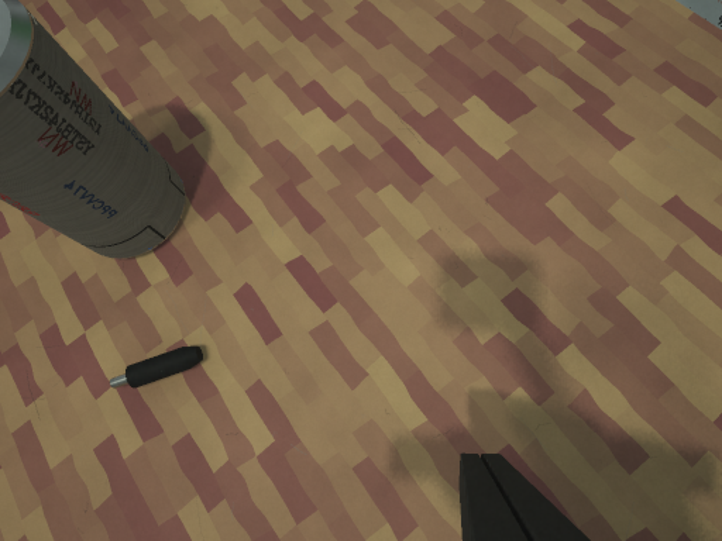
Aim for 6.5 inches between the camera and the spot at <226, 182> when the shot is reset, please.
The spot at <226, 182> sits 10.6 inches from the camera.
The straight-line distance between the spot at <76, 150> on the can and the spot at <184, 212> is 3.3 inches.
